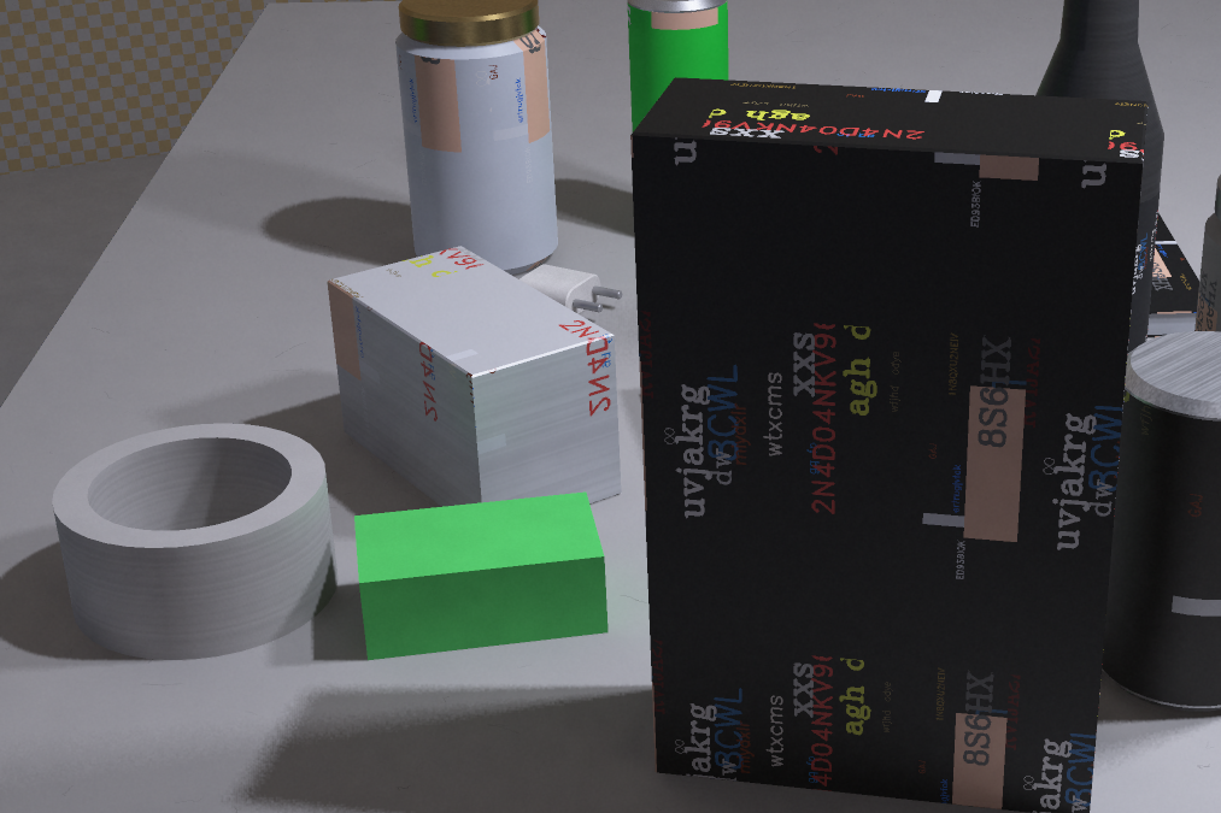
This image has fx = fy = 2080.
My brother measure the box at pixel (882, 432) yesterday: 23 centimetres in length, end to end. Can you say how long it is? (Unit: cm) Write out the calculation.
True size ≈ 23.0 cm, as given
There's nothing to calculate: the length is 23.0 cm.
